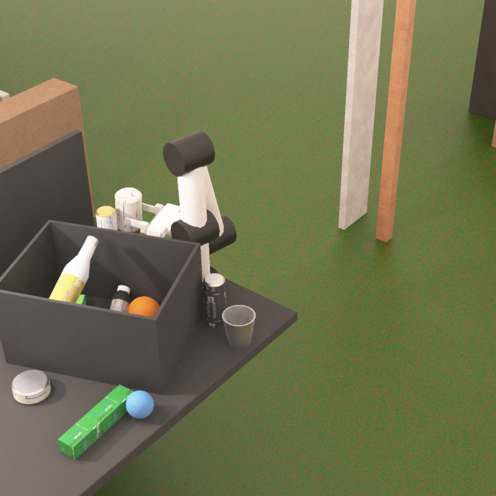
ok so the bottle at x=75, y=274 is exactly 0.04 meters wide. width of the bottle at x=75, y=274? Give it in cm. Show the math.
Physical size = 4.0 cm (your figure)
So the width is 4.0 cm.
